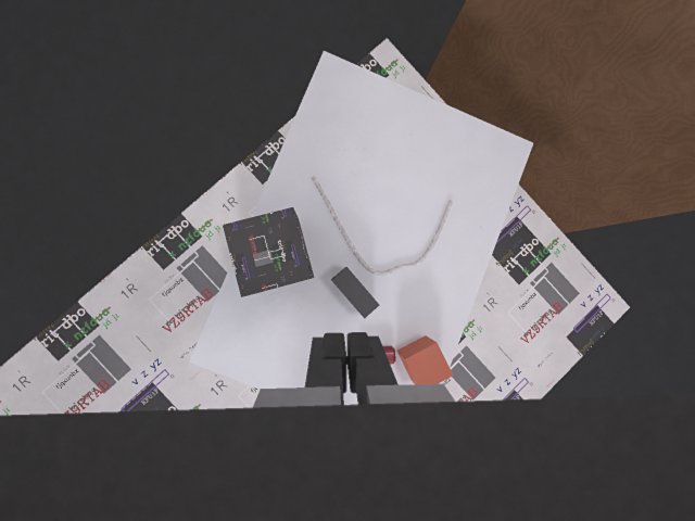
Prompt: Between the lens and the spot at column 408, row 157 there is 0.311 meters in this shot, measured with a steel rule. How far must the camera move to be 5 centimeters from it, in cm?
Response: 26.1

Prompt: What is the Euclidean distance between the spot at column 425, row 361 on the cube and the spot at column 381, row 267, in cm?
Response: 9.4

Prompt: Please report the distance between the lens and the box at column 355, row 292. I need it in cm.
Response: 26.8

